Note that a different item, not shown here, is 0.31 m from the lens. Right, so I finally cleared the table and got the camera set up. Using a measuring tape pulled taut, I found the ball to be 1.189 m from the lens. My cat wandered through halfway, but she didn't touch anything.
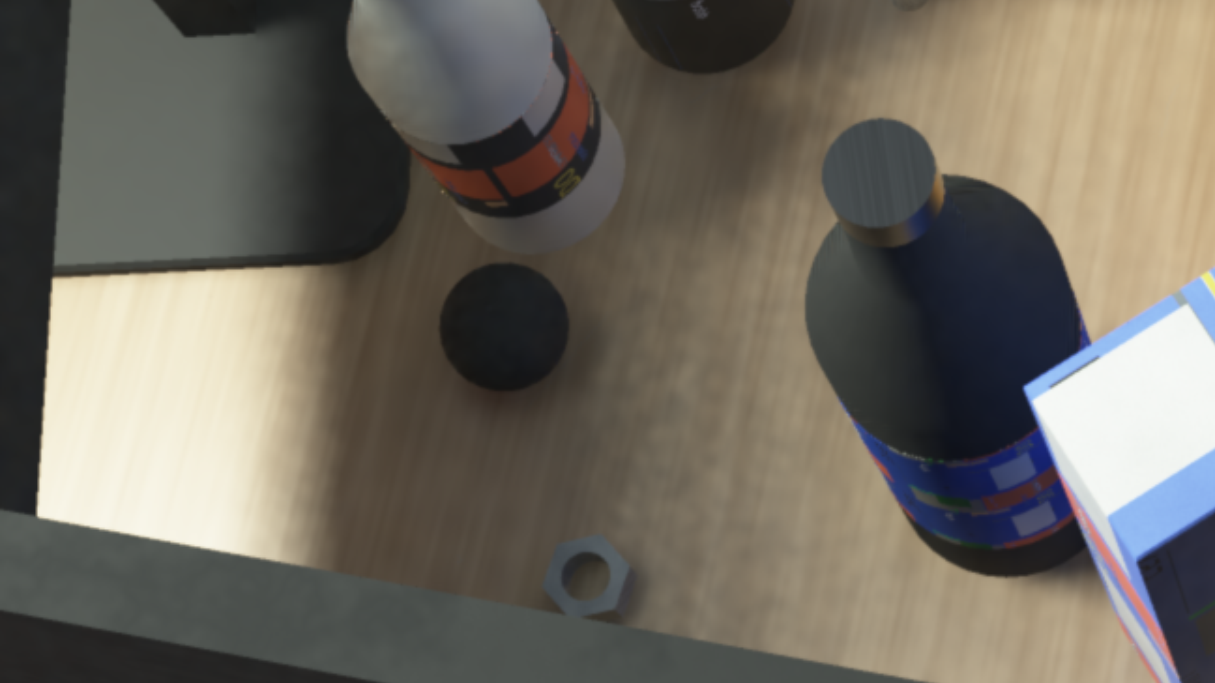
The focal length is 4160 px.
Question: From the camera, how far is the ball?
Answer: 1.189 m

